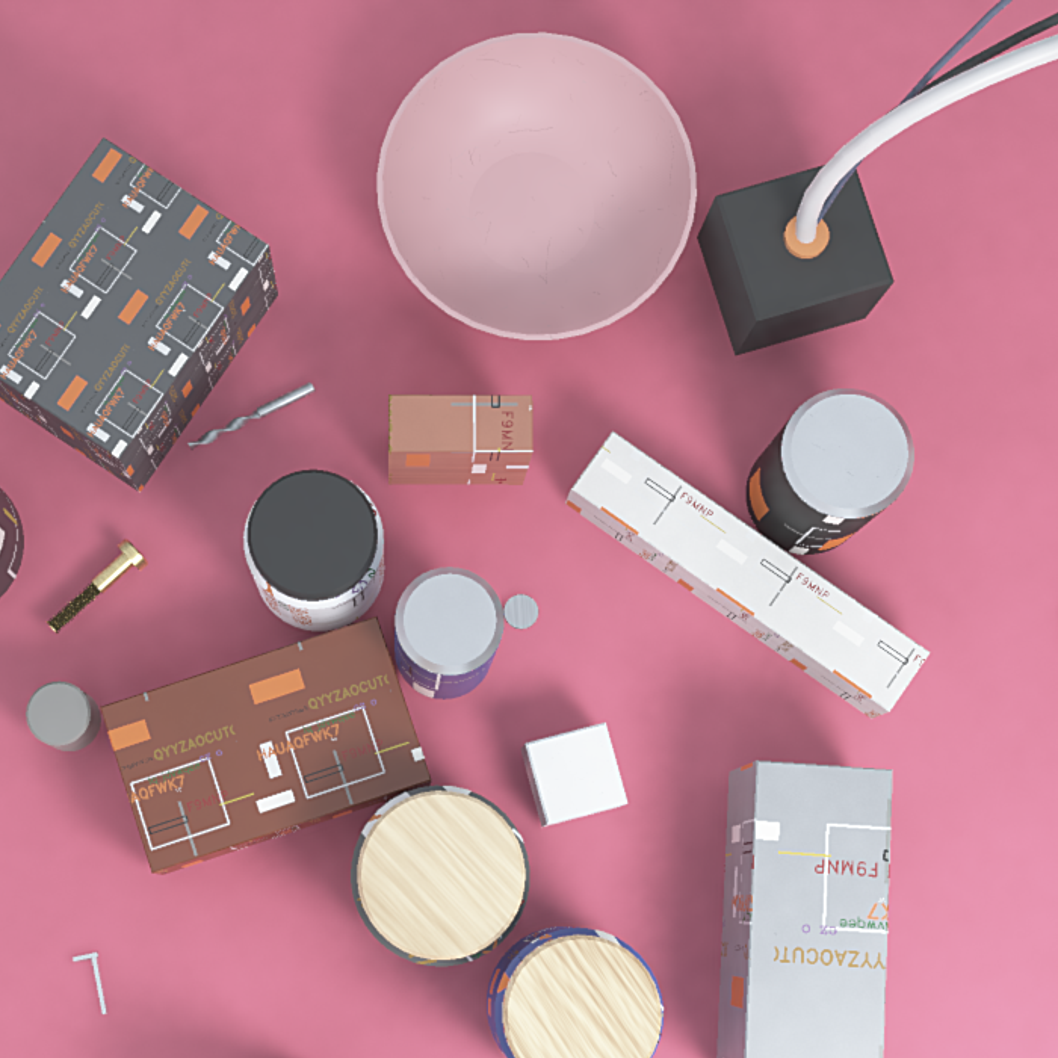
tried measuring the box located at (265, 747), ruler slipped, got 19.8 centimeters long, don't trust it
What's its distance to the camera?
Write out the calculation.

Actual size: about 14.9 cm
Endpoints: (128, 791), (404, 701)
Size in the image = sqrt((404 - 128)^2 + (791 - 701)^2) = 290 px
Focal length: about 2220 px
Depth = focal length * actual size / size in the image = 2220 * 14.9 / 290 = 114.1 cm
